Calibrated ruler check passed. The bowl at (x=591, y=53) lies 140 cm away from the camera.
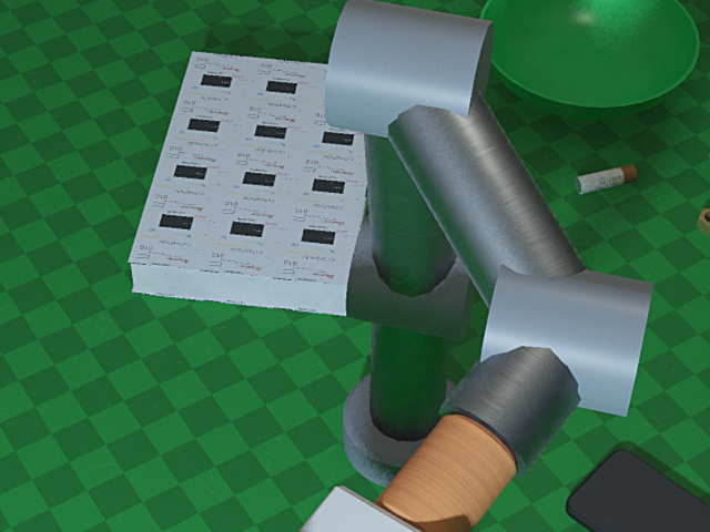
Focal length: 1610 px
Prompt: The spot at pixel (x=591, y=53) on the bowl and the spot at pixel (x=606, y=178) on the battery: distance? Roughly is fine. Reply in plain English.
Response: Straight-line distance, the spot at pixel (x=591, y=53) on the bowl to the spot at pixel (x=606, y=178) on the battery: 16 cm.

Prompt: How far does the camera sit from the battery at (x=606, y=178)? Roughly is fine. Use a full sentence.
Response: The camera is separated from the battery at (x=606, y=178) by 128 cm.

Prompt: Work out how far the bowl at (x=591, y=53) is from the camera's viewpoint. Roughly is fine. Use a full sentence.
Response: The bowl at (x=591, y=53) is at a depth of 140 cm.

